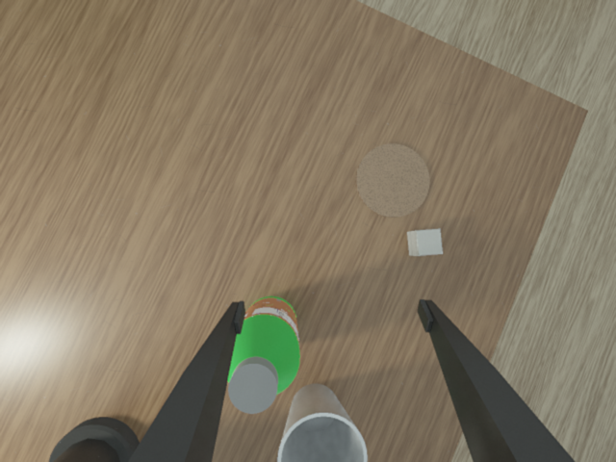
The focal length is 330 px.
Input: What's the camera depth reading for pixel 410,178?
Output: 400 millimeters.
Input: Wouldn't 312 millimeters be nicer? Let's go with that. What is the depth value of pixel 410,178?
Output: 400 millimeters.
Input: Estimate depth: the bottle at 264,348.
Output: 228 millimeters.
